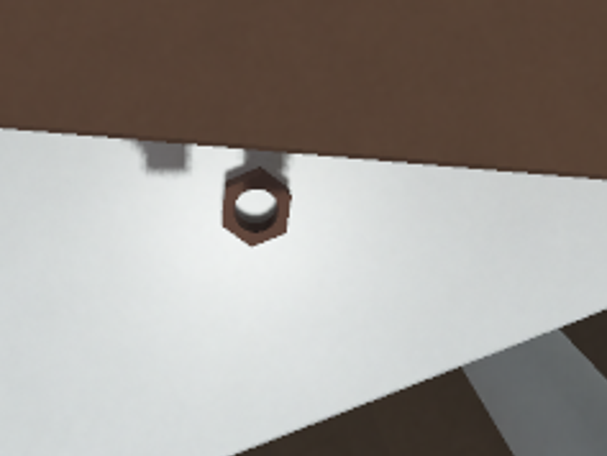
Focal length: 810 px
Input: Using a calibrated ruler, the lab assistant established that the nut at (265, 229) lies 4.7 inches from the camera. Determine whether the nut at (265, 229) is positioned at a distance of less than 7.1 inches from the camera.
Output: yep
